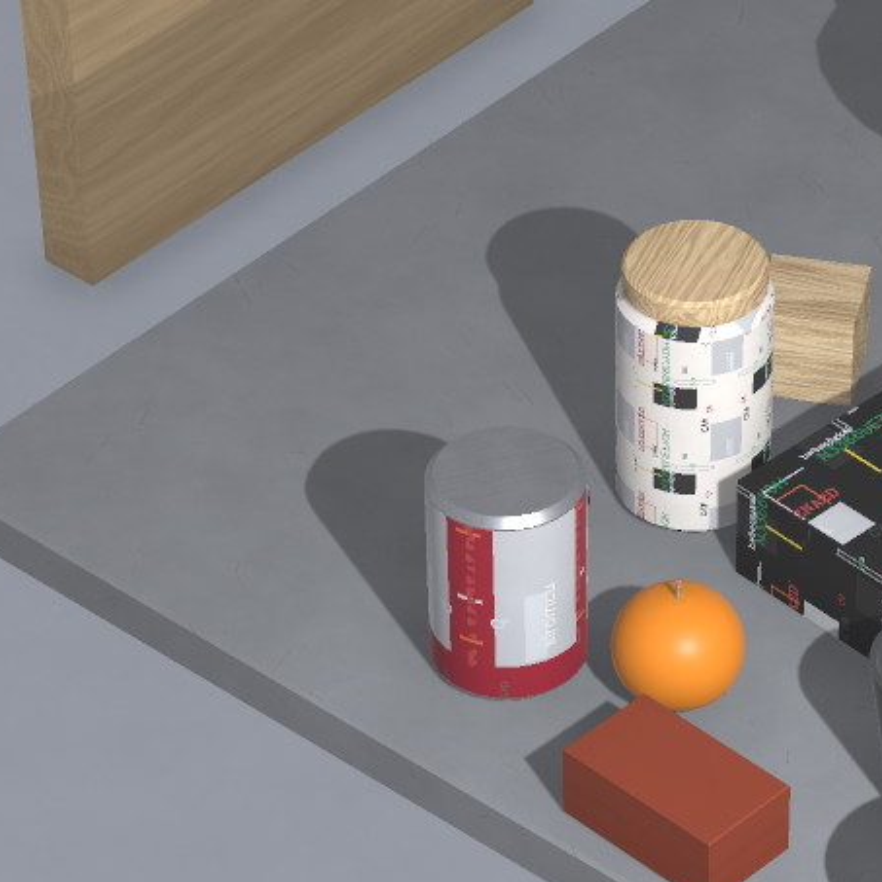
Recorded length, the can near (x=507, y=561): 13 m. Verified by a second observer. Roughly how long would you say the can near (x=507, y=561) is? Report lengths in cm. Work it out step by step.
13 m can't be right, so I'll go by the picture.
Distance ≈ 211.5 cm
Edges: (506, 427), (506, 699)
Span in pixels = 699 − 427 = 272 px
Focal length ≈ 4600 px
Actual span = distance × span in pixels ÷ focal length = 211.5 × 272 ÷ 4600 = 12.5 cm
